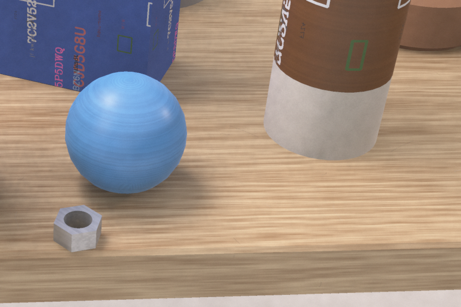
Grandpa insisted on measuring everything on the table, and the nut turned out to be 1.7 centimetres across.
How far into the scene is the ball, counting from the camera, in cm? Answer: approximately 35.2 centimetres
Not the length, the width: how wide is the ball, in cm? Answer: approximately 4.5 centimetres
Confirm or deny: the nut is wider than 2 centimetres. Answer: no
